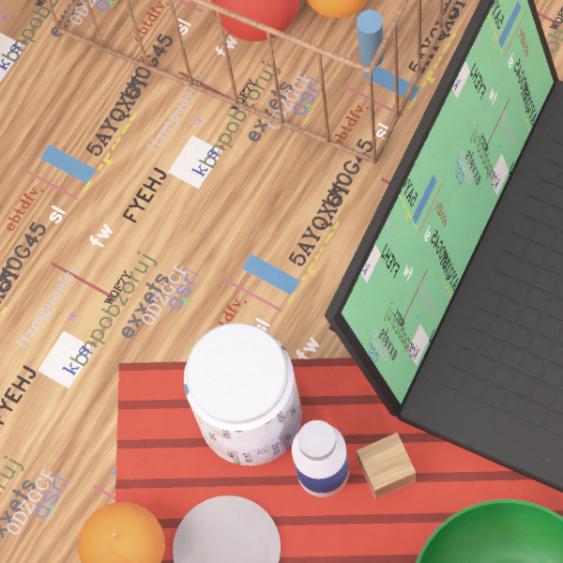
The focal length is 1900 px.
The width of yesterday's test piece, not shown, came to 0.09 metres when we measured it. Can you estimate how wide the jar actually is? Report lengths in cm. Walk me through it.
Depth ≈ 150.8 cm
Opposite edges: (192, 411), (294, 377)
Size in the image = sqrt((294 - 192)^2 + (411 - 377)^2) = 108 px
Real size = depth * size in the image / focal length = 150.8 * 108 / 1900 = 8.6 cm
